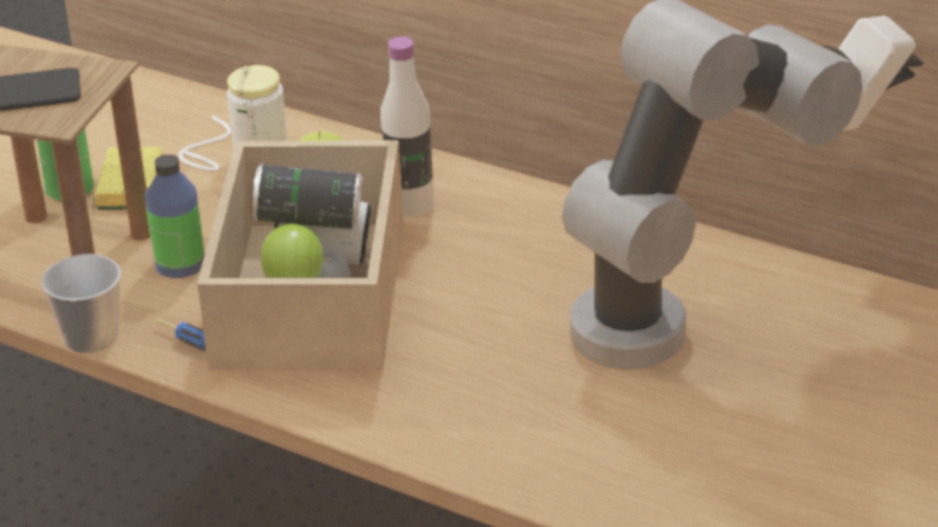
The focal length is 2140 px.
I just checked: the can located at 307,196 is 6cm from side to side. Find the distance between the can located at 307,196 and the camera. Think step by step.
Real span = 6.0 cm, as given
Opposite edges: (304, 223), (309, 169)
Span in pixels = sqrt((309 - 304)^2 + (223 - 169)^2) = 54 px
Distance = focal length * real span / span in pixels = 2140 * 6.0 / 54 = 237.8 cm
